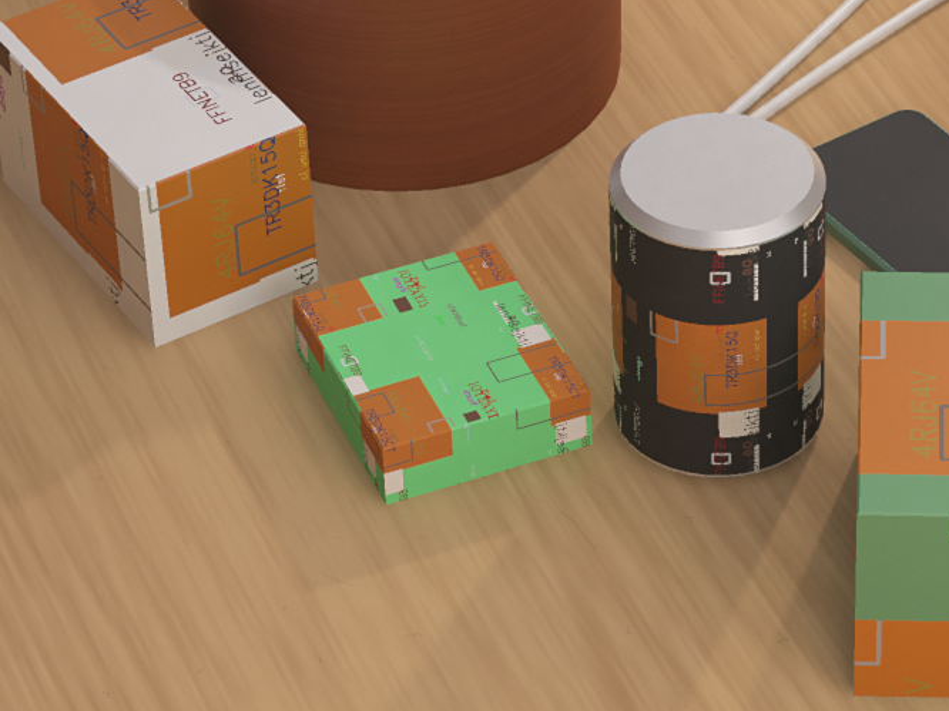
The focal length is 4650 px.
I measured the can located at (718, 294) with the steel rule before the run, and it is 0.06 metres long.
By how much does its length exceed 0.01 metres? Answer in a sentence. Going by the figure you gave, it's 0.05 metres.
